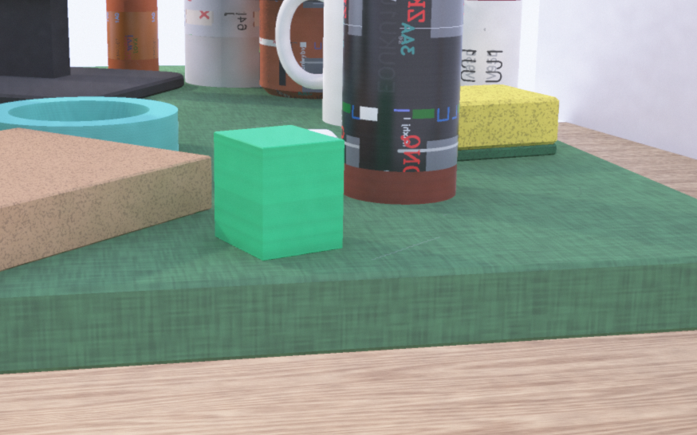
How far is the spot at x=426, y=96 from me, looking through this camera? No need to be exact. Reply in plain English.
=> Looks like 49 centimeters.
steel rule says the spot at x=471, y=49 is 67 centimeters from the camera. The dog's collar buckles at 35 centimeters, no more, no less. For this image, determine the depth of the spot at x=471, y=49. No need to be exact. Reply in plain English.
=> The answer is 67 centimeters.
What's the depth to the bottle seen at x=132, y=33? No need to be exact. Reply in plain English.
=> 93 centimeters from the camera.
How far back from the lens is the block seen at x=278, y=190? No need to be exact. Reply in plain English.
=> The camera is 40 centimeters from the block seen at x=278, y=190.
